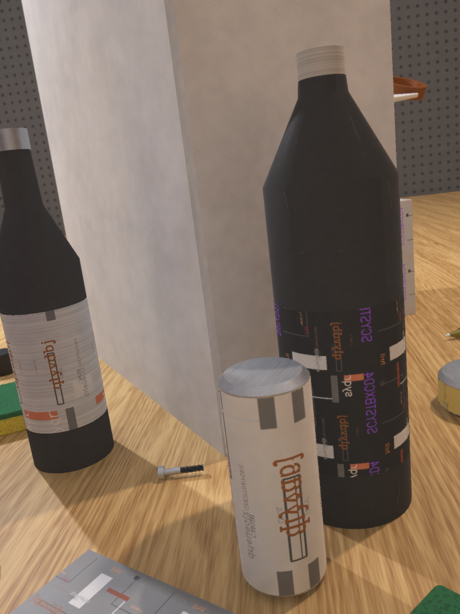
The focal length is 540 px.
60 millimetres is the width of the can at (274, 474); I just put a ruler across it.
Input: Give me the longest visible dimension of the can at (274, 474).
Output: 164 millimetres
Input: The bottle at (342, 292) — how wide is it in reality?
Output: 100 millimetres
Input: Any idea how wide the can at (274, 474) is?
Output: 60 millimetres
